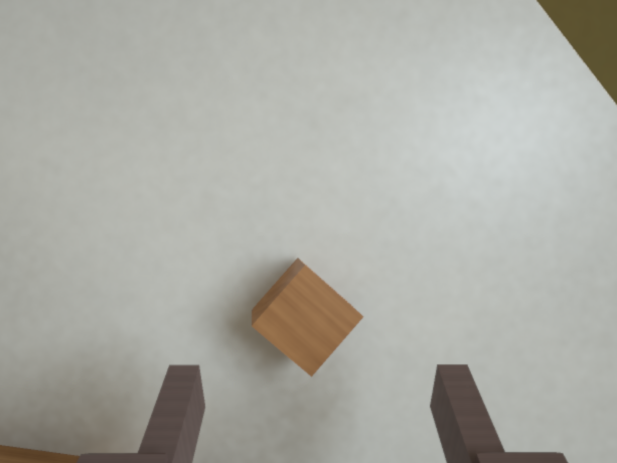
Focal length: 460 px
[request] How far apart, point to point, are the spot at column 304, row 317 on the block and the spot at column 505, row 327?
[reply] 8.5 cm
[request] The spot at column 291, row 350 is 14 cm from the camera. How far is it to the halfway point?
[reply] 7 cm
